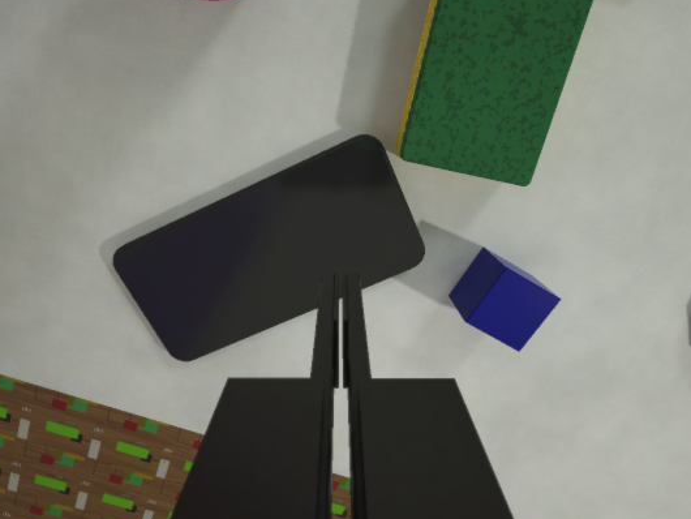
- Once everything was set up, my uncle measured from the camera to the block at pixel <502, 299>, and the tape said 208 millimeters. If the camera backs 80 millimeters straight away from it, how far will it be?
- 288 millimeters
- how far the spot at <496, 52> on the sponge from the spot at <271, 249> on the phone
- About 138 millimeters
